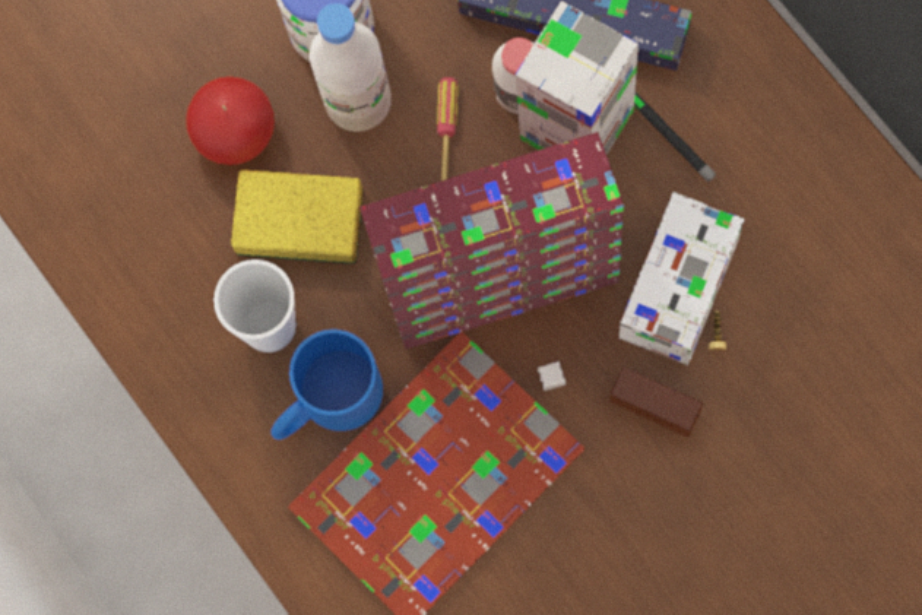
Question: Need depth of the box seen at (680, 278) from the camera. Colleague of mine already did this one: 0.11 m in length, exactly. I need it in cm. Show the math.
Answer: Physical size: about 11.0 cm (as stated)
Endpoints: (652, 349), (709, 206)
Size in pixels = sqrt((709 - 652)^2 + (349 - 206)^2) = 154 px
Focal length: about 2700 px
Depth = focal length * physical size / size in pixels = 2700 * 11.0 / 154 = 192.9 cm
